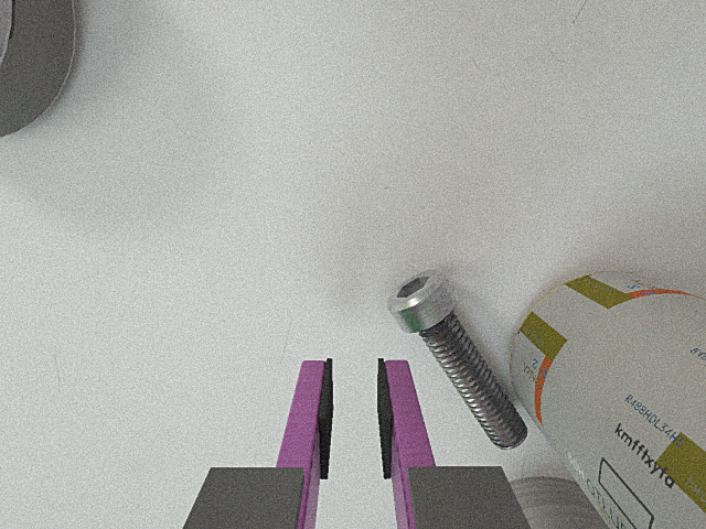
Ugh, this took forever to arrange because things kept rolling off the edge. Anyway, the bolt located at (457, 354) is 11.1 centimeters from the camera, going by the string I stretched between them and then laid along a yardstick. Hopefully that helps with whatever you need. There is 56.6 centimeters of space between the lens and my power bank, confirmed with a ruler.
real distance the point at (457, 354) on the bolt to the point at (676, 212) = 7.7 centimeters
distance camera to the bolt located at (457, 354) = 11.1 centimeters
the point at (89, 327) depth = 12.4 centimeters
